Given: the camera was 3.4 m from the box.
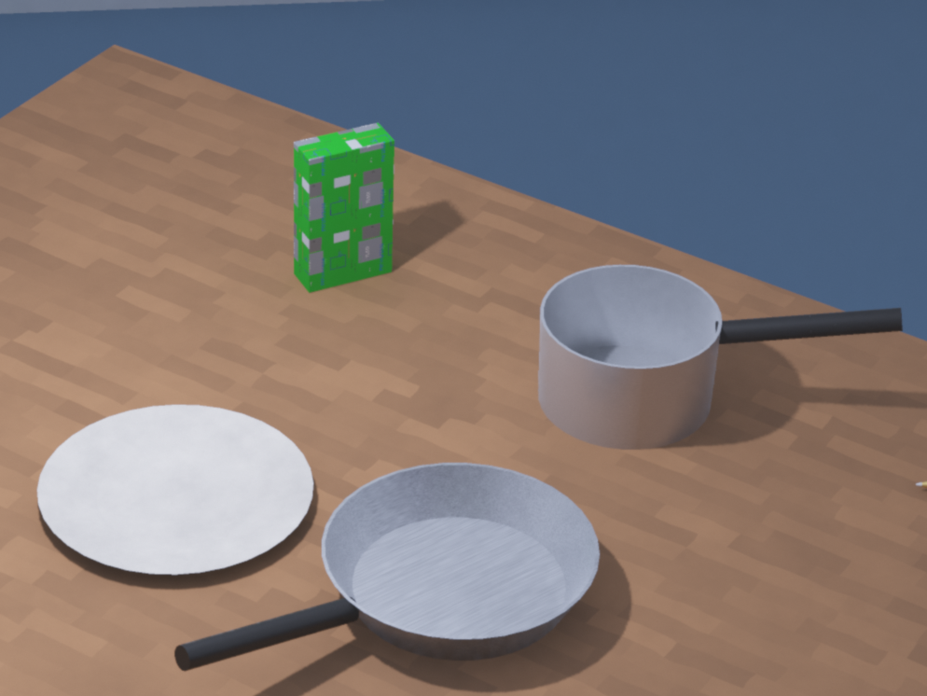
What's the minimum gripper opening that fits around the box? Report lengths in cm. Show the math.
Depth = 340.0 cm, as given
Edge pixels: (294, 208), (393, 208)
Apparent size = 393 − 294 = 99 px
Focal length ≈ 2920 px
True size = depth × apparent size ÷ focal length = 340.0 × 99 ÷ 2920 = 11.5 cm
